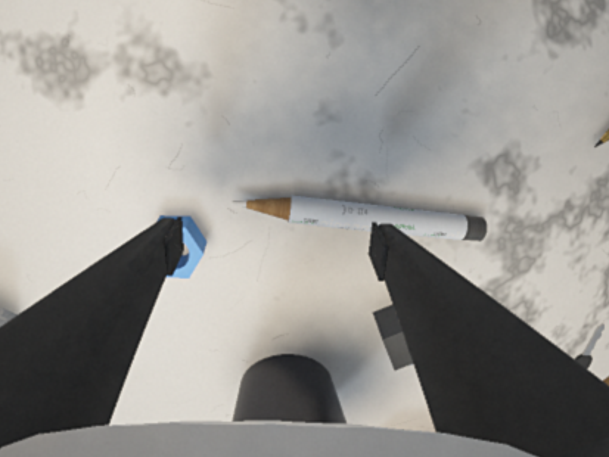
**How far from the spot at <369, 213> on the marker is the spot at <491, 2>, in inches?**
4.4

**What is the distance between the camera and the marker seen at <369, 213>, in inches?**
7.5

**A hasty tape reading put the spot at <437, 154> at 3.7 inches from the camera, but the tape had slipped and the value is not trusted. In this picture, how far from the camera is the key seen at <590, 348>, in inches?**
10.2

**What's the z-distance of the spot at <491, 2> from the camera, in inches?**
6.5

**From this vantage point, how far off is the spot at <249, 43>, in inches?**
6.6

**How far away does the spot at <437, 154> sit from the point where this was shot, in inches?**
7.6

